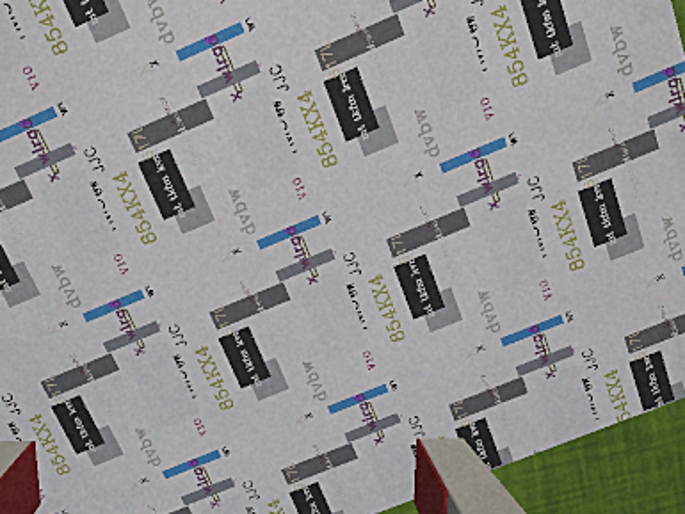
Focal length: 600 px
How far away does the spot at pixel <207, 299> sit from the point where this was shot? Looks like 17.7 cm.
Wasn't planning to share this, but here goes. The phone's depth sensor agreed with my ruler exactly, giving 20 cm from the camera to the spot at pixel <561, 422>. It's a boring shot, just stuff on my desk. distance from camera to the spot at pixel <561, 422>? That's given as 20 cm.
